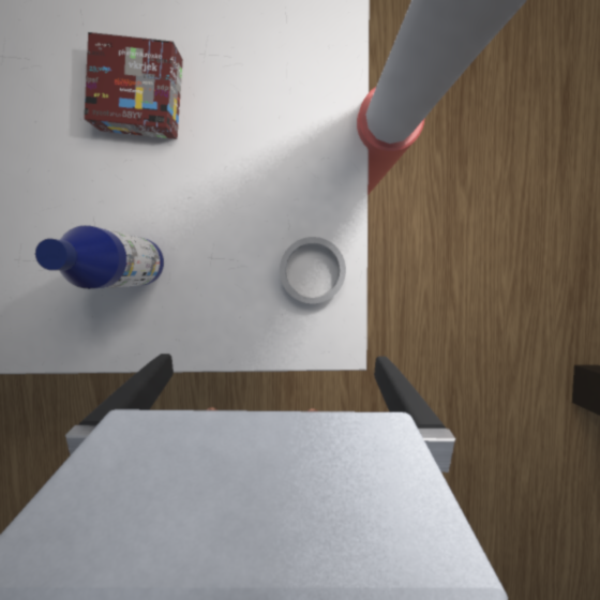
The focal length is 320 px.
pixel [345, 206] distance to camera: 0.458 metres.
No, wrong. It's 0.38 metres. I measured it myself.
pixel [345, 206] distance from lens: 0.38 metres.
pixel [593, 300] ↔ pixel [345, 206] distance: 1.071 metres.
